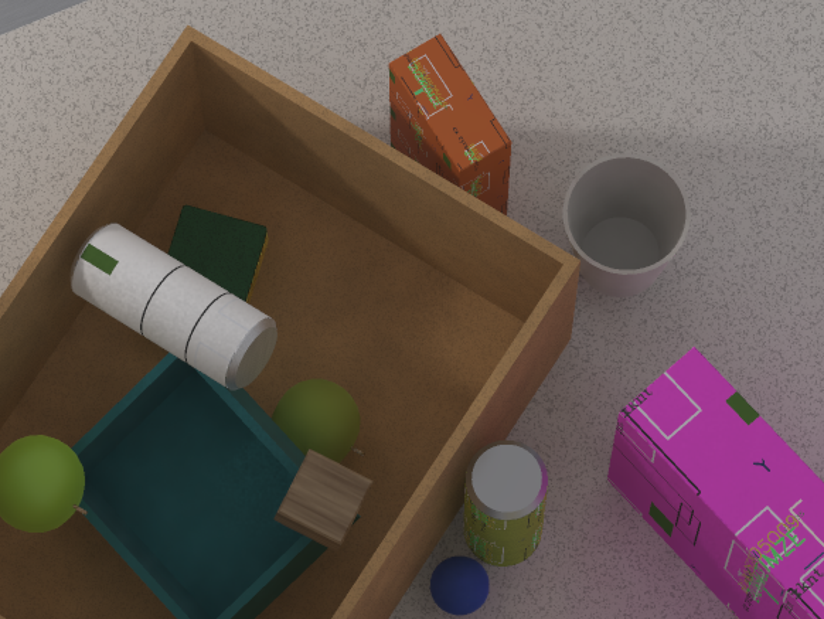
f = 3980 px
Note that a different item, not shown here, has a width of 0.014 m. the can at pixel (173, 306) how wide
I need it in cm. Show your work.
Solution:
Depth ≈ 254.8 cm
Edge pixels: (151, 341), (194, 271)
Apparent size = √((194 − 151)² + (341 − 271)²) = 82 px
Real size = depth × apparent size / focal length = 254.8 × 82 / 3980 = 5.2 cm
